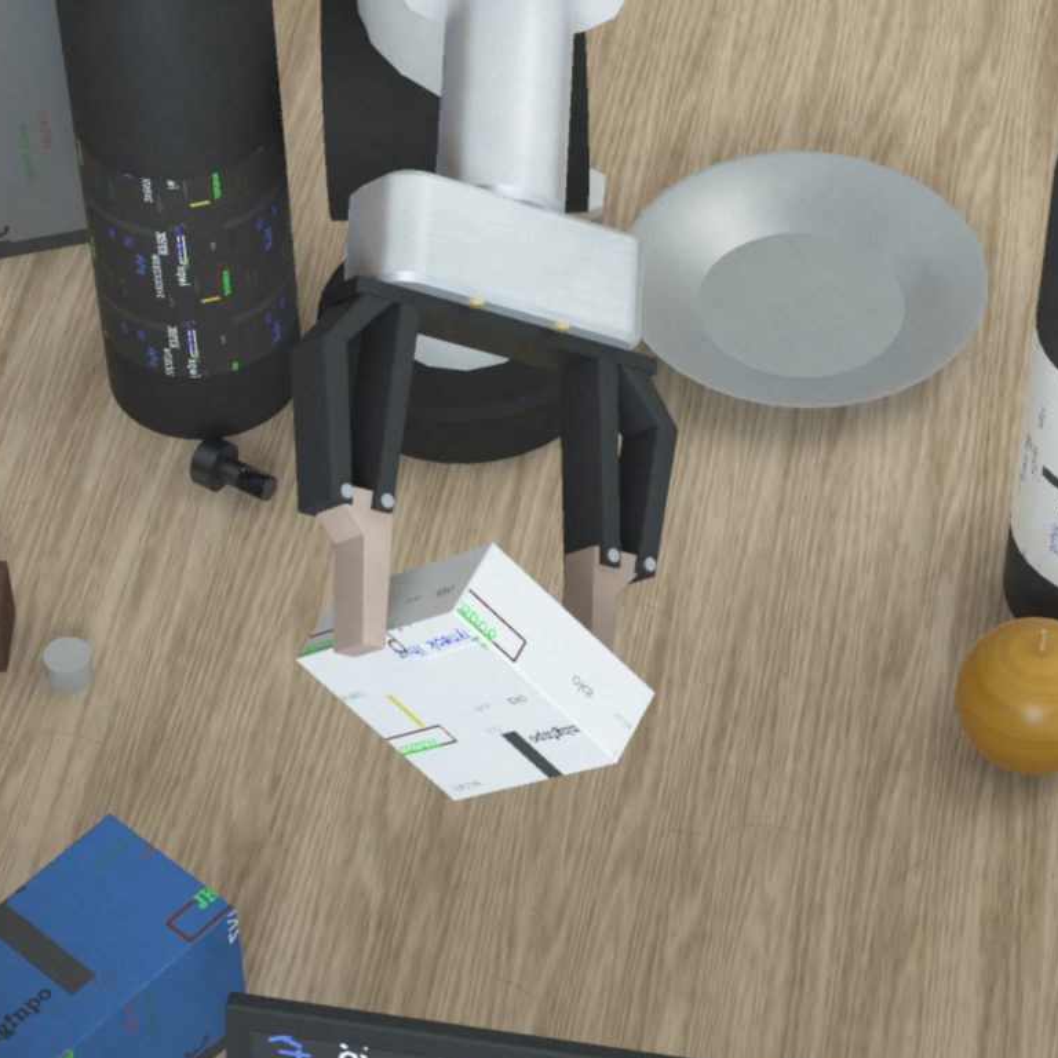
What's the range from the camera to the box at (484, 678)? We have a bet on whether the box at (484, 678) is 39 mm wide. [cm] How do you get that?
Actual size ~ 8.1 cm
Endpoints: (389, 596), (583, 769)
Size in the image = sqrt((583 - 389)**2 + (769 - 596)**2) = 260 px
Focal length ~ 3650 px
Depth = focal length * actual size / size in the image = 3650 * 8.1 / 260 = 113.7 cm
